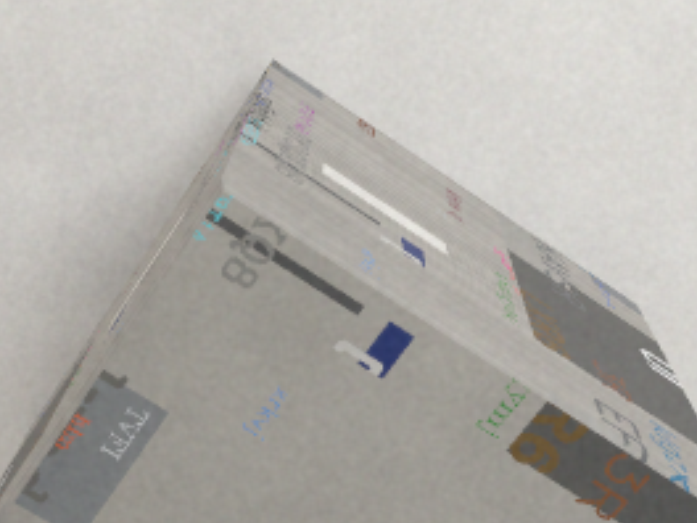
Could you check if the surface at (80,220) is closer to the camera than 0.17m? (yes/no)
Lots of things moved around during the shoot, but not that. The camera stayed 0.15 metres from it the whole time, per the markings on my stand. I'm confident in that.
Yes
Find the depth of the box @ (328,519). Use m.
0.104m
